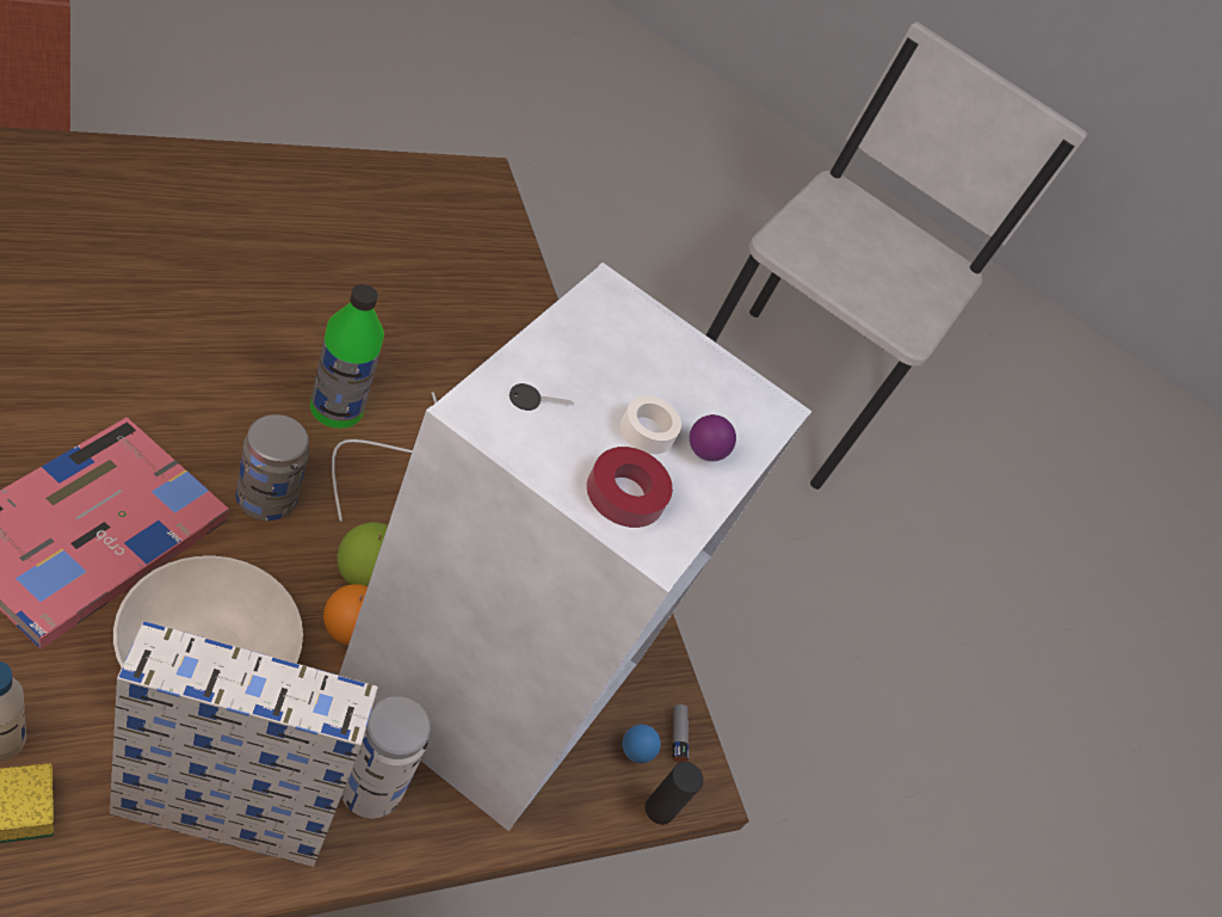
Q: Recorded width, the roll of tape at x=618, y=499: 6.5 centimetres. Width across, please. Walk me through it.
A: Real span = 6.5 cm (from the question)
So the width is 6.5 cm.
